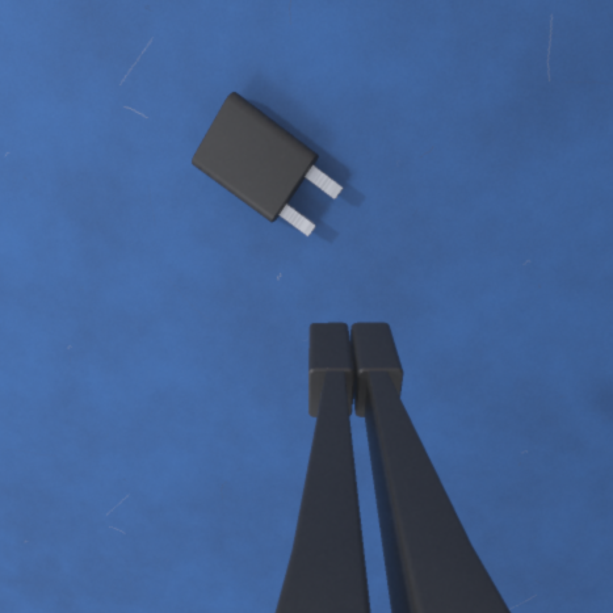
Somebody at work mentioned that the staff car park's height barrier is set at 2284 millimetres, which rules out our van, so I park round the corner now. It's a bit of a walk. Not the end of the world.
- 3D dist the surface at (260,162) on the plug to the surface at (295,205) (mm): 28
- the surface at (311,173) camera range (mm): 183
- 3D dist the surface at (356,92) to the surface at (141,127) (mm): 107
